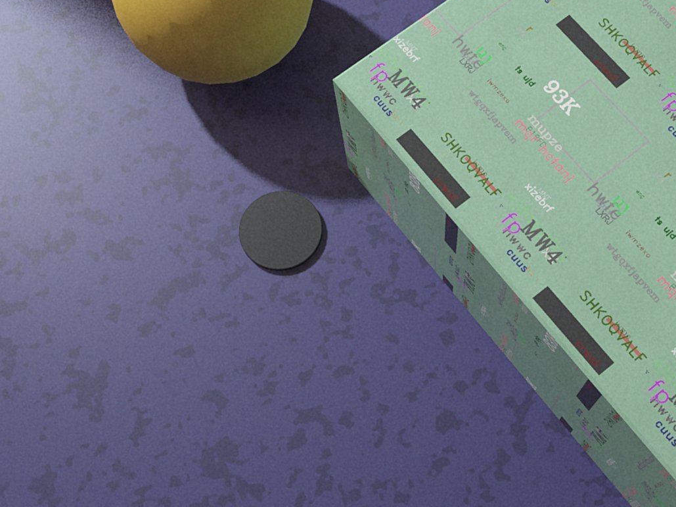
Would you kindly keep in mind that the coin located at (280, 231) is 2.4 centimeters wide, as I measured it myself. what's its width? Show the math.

Real span = 2.4 cm (your figure)
There's nothing to calculate: the width is 2.4 cm.
